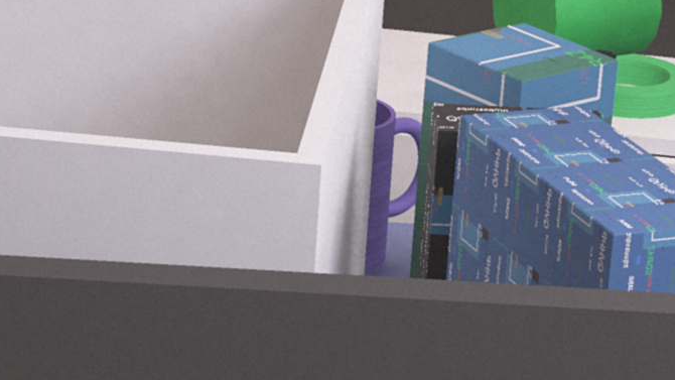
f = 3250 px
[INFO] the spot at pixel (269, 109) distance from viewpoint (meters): 1.9
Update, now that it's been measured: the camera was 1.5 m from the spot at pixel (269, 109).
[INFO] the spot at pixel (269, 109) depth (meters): 1.5
